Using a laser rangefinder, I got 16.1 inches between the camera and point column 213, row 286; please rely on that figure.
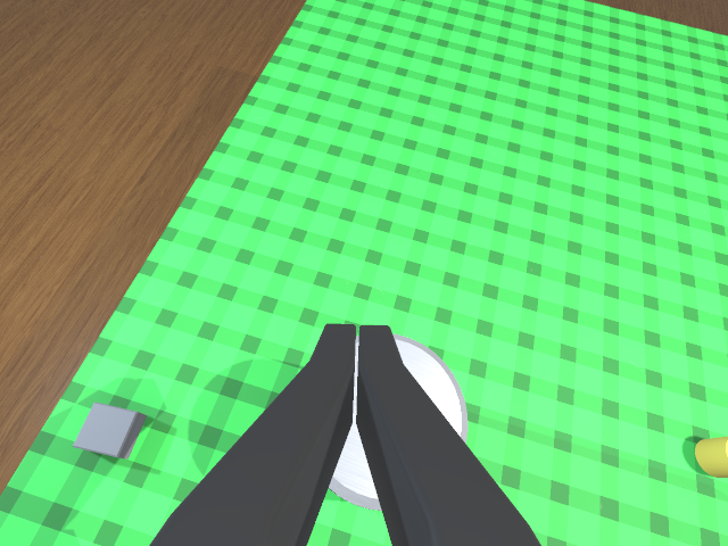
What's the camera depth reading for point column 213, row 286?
16.1 inches

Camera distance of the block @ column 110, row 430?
12.8 inches

